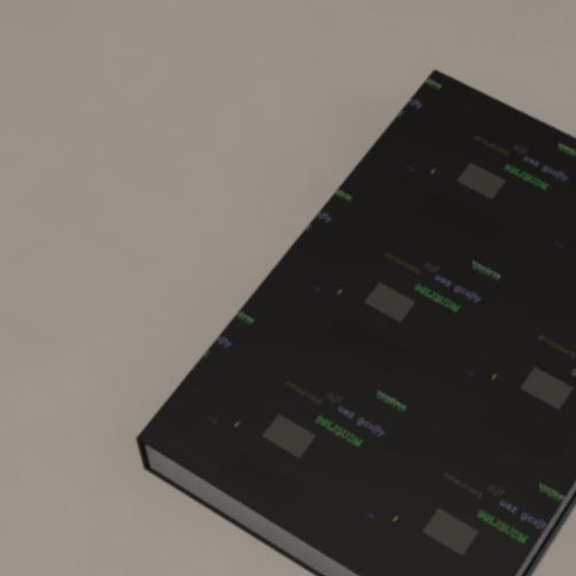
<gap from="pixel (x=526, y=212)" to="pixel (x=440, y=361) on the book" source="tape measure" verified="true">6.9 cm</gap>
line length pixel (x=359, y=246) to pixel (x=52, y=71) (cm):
16.1
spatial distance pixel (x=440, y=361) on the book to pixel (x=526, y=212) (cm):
6.9
